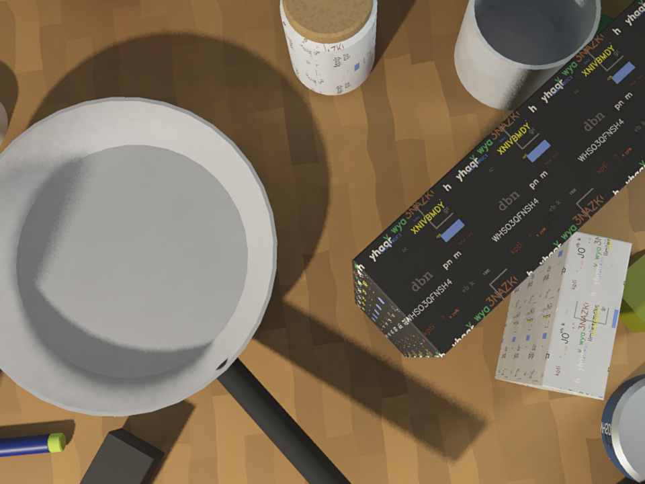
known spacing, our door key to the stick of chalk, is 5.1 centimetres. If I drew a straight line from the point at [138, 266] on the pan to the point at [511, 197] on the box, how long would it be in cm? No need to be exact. 38
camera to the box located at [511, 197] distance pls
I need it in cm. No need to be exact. 37
